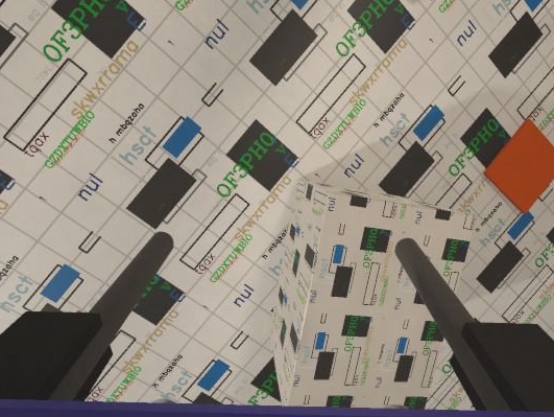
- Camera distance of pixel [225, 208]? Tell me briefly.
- Depth: 27 cm.
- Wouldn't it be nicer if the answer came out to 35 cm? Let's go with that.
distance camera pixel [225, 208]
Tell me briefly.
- Pixel [225, 208] sits about 27 cm away.
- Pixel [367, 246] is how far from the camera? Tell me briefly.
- 18 cm, roughly.
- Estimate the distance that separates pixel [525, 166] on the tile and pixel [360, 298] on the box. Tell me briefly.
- Straight line: 26 cm.
